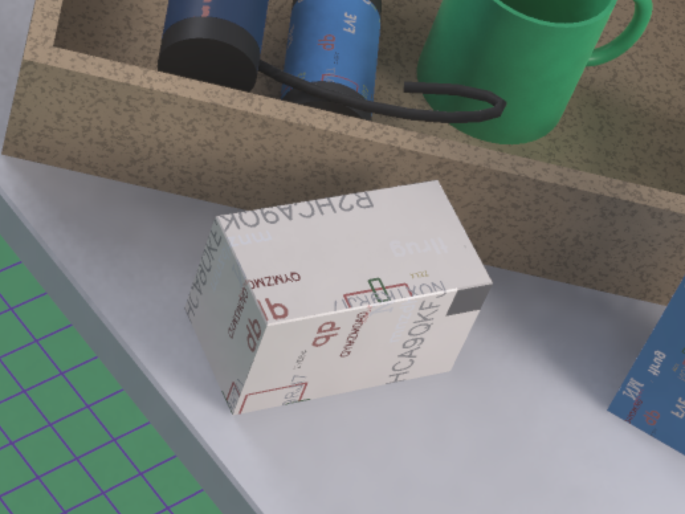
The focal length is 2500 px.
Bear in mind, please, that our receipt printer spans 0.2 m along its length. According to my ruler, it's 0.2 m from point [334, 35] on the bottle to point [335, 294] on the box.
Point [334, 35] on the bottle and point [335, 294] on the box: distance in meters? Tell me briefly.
Straight-line distance, point [334, 35] on the bottle to point [335, 294] on the box: 0.2 m.

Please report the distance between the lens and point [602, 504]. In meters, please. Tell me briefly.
The distance between the lens and point [602, 504] is 1.3 m.

